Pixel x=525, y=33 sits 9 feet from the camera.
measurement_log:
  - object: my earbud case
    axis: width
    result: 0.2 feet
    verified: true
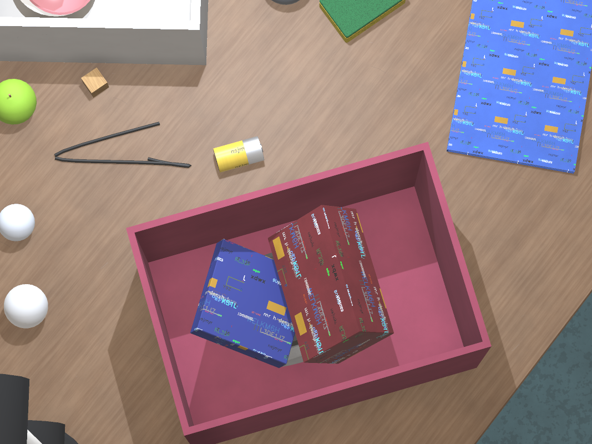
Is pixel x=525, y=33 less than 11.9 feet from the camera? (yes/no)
Yes

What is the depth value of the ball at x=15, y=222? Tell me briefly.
The z-distance from the camera to the ball at x=15, y=222 is 8.7 feet.

